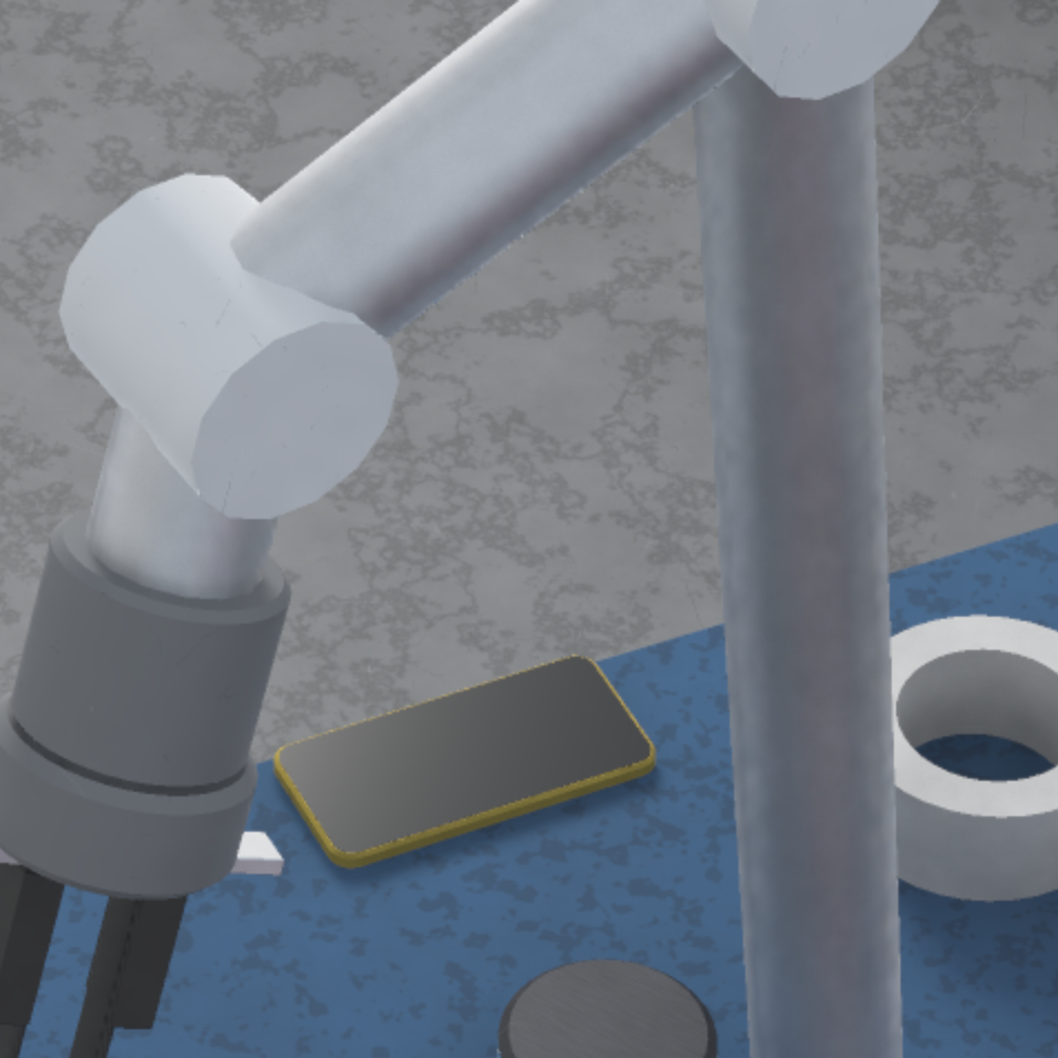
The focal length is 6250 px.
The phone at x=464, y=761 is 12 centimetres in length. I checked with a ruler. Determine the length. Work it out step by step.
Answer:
True size = 12.0 cm (given)
Answer: 12.0 cm
